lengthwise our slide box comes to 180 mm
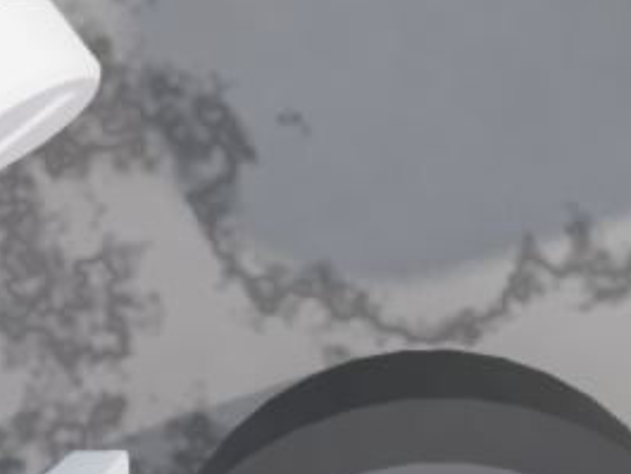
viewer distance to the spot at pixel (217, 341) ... 135 mm
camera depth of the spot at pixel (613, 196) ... 126 mm
